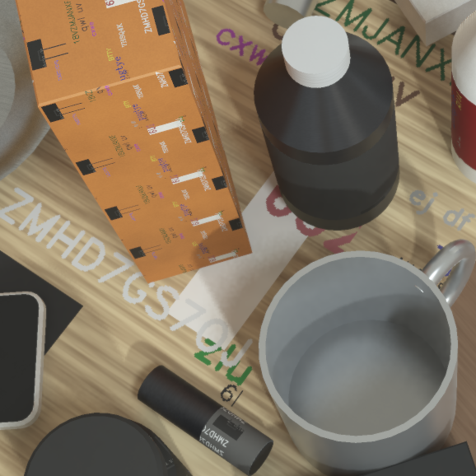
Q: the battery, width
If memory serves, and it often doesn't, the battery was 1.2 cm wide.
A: 2.1 cm wide.
